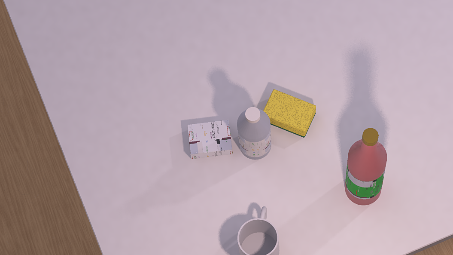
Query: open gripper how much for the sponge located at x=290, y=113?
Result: approximately 0.07 meters
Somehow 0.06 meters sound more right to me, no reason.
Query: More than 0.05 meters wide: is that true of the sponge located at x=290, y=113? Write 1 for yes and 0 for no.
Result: 1
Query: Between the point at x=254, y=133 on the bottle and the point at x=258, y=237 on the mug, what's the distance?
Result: approximately 0.22 meters
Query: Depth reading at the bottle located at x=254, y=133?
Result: approximately 2.58 meters
